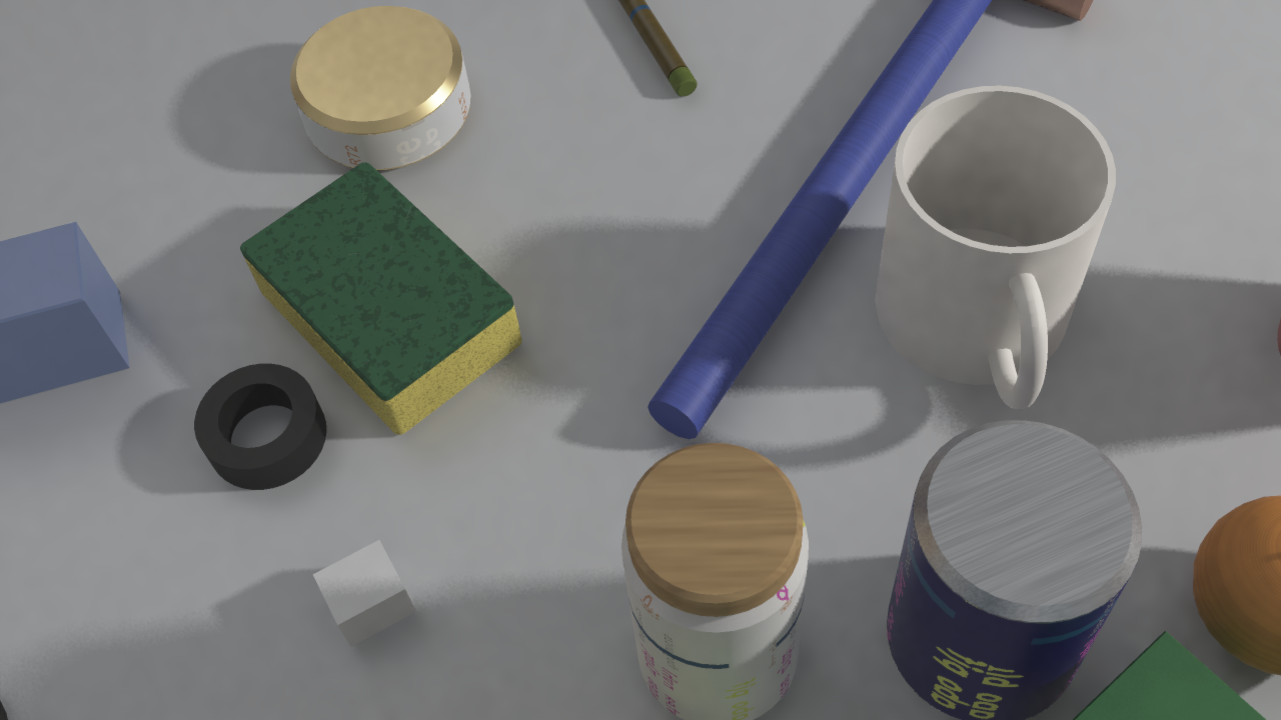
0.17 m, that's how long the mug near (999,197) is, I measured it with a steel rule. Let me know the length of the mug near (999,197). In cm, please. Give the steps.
True size ≈ 17.0 cm (your figure)
Answer: 17.0 cm
